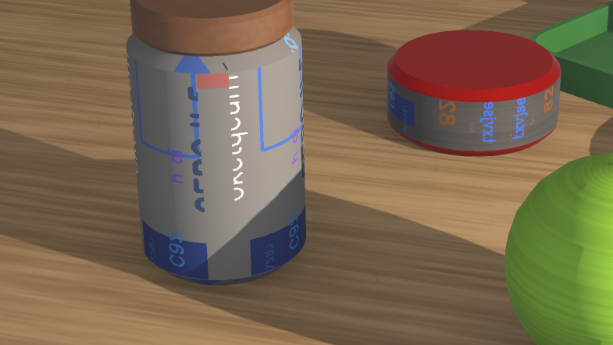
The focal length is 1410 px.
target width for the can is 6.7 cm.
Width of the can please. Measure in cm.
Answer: roughly 8.3 cm
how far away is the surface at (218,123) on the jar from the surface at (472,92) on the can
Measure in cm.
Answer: About 16.5 cm apart.
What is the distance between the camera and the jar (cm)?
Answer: Maybe 52.8 cm.
